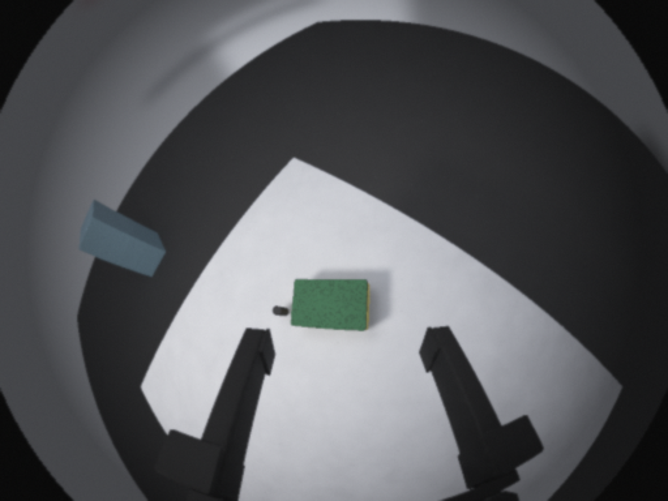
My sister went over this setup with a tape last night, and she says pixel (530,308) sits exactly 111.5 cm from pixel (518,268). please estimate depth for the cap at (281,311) 32.7 cm
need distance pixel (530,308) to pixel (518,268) 111.5 cm
